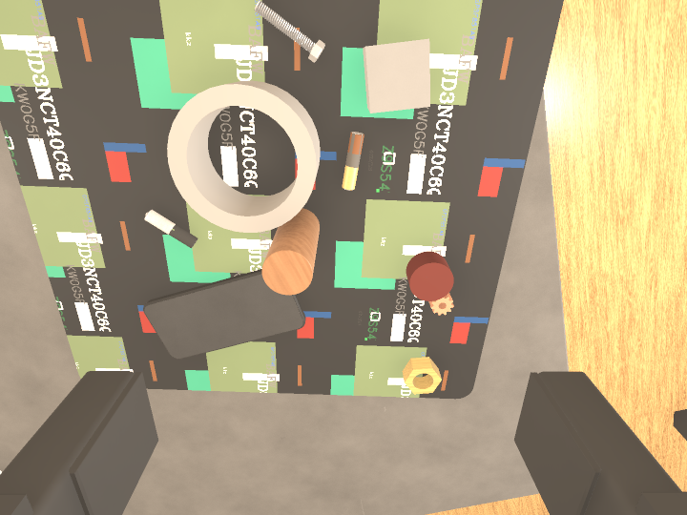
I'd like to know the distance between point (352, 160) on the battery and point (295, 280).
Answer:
0.11 m
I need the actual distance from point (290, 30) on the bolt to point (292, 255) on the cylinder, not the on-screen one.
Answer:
0.15 m
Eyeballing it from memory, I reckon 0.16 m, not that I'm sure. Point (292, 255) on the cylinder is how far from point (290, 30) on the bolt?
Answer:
0.15 m
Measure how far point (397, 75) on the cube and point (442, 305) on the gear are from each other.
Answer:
0.2 m
